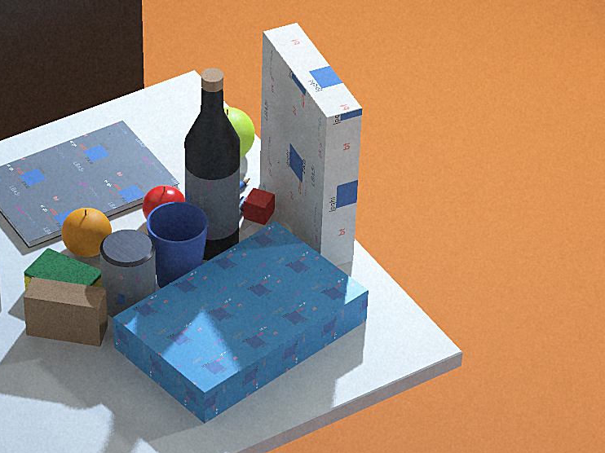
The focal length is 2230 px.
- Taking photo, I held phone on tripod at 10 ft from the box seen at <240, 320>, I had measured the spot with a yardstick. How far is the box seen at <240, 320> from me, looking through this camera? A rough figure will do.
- 10 ft.
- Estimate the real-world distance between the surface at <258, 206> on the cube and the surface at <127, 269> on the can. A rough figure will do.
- ~1 ft.
